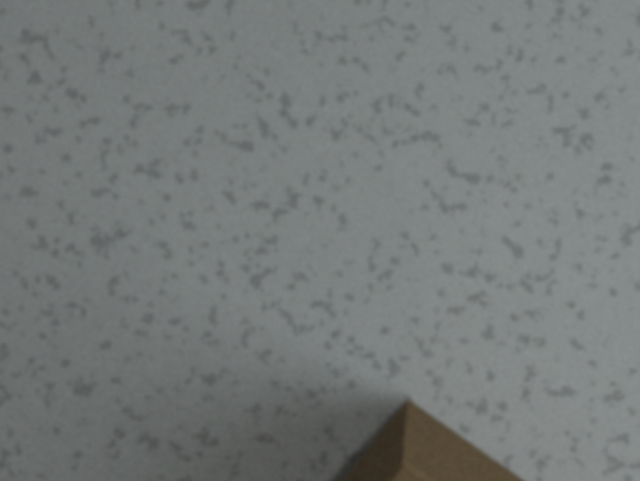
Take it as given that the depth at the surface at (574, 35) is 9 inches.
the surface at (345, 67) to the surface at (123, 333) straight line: 3 inches
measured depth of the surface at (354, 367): 10 inches
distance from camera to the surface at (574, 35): 9 inches
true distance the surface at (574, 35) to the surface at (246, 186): 3 inches
